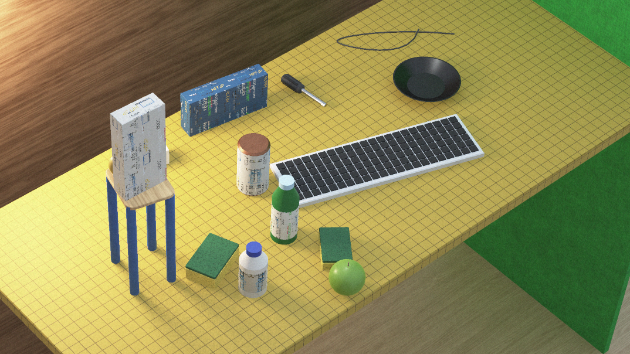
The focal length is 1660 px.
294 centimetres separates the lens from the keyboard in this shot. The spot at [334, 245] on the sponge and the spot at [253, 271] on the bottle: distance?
17 centimetres.
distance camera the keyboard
294 centimetres.
